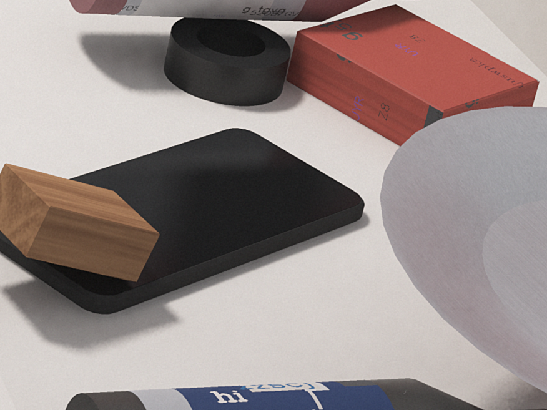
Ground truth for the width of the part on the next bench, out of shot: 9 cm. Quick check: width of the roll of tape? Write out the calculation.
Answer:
Distance from the camera ≈ 103.5 cm
Endpoints: (167, 49), (286, 72)
Size in pixels = √((286 - 167)² + (72 - 49)²) = 121 px
Focal length ≈ 2300 px
Real size = distance from the camera × size in pixels / focal length = 103.5 × 121 / 2300 = 5.4 cm
